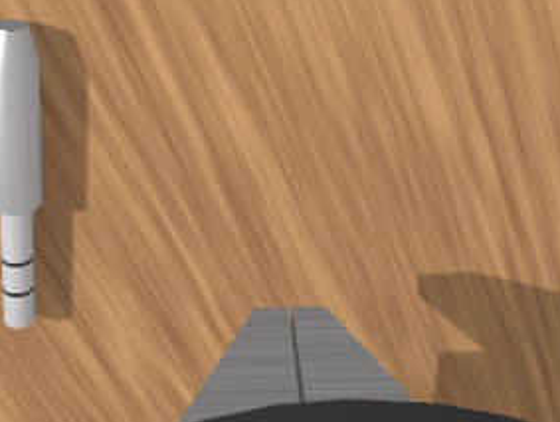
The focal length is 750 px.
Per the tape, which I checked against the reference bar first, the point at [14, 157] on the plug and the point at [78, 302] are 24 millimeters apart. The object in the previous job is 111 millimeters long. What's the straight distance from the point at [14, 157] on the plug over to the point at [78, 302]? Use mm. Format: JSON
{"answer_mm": 24}
